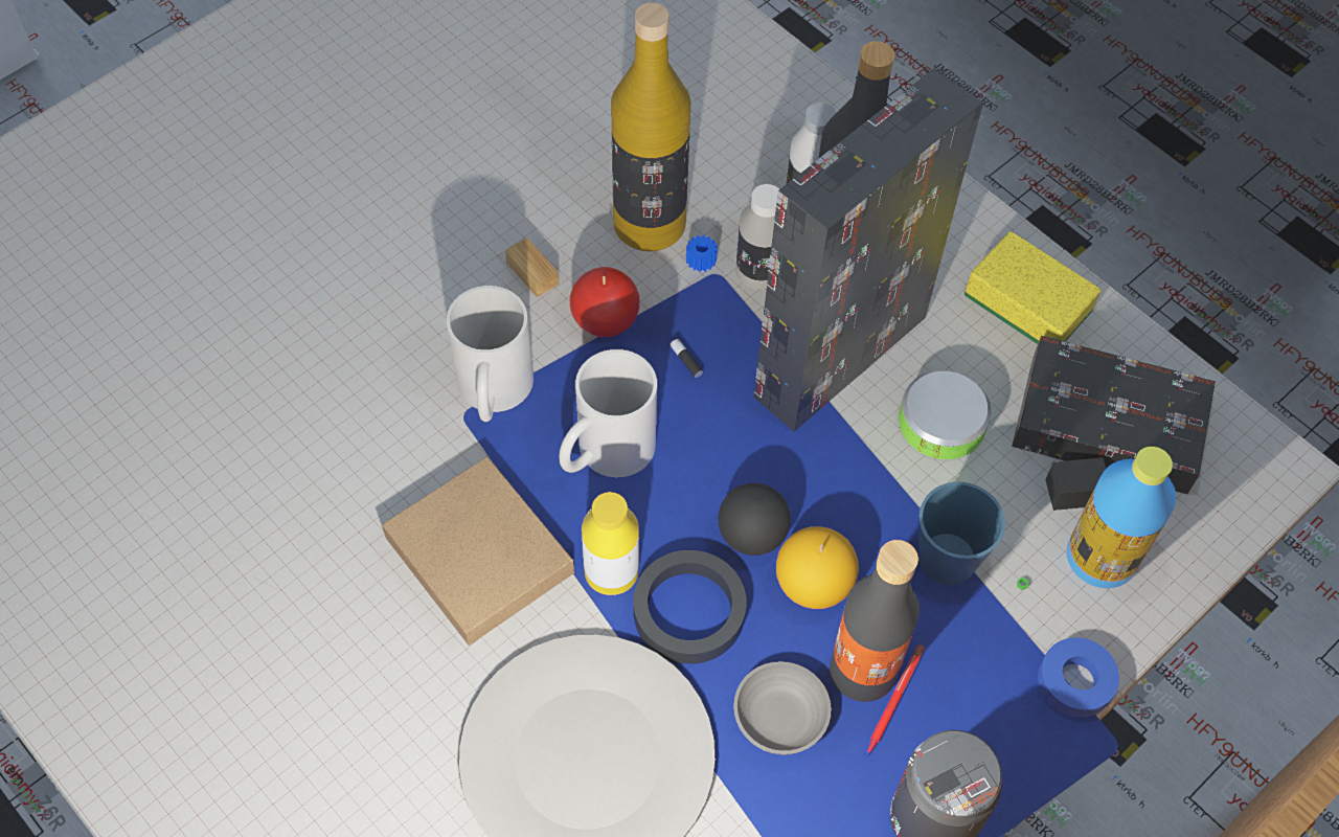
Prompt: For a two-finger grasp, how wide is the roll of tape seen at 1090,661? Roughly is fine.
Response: 7 centimetres.

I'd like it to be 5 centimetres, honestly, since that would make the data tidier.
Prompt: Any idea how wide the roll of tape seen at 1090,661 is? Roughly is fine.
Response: 7 centimetres.

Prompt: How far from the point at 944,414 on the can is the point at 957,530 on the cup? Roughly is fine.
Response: 11 centimetres.

